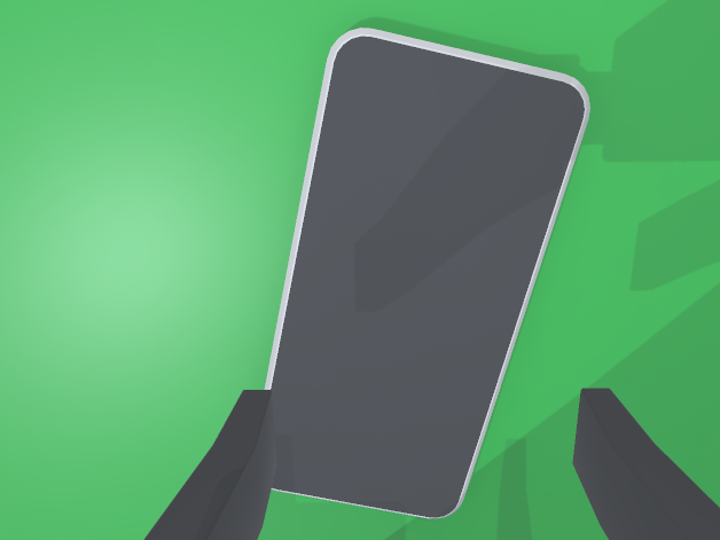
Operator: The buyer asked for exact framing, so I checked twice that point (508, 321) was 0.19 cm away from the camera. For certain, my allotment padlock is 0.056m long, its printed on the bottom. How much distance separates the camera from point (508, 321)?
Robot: Roughly 0.194m. The 0.19 cm figure must have the wrong number or unit.
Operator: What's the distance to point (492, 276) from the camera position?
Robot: Roughly 0.189m
